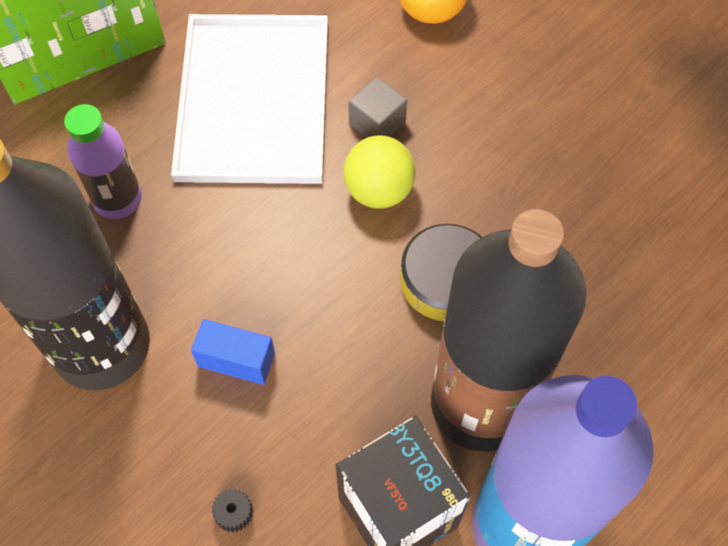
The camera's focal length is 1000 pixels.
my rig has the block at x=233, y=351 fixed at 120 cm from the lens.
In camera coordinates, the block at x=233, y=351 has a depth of 120 cm.
